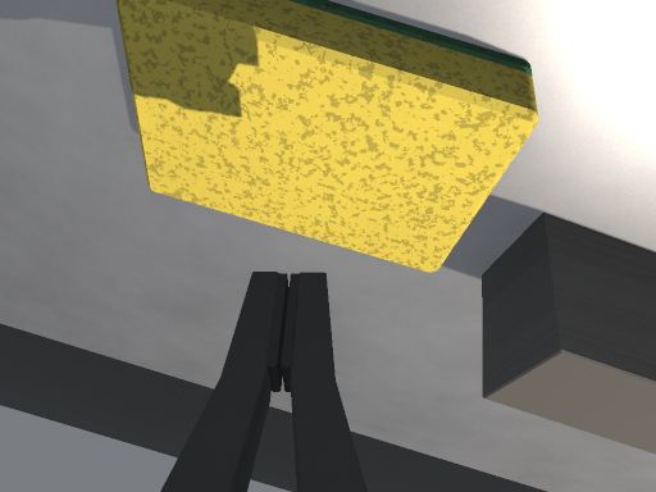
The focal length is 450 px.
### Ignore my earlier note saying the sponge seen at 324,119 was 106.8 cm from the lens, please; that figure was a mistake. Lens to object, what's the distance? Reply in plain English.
That's 12.4 cm.

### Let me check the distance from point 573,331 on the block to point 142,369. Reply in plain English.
They're about 268.6 cm apart.

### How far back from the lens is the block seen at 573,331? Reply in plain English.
13.6 cm.

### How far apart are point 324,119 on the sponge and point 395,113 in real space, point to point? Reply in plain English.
Estimated: 1.9 cm.

